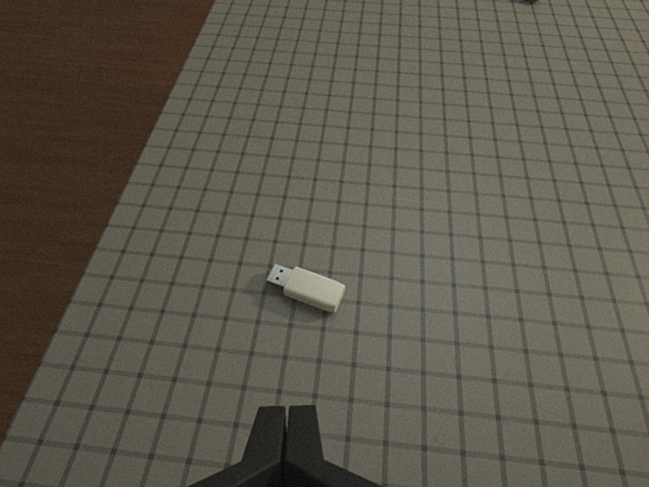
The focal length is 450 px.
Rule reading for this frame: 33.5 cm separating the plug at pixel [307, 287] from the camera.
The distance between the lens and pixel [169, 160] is 42.4 cm.
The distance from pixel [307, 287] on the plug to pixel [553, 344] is 18.1 cm.
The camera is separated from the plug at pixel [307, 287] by 33.5 cm.
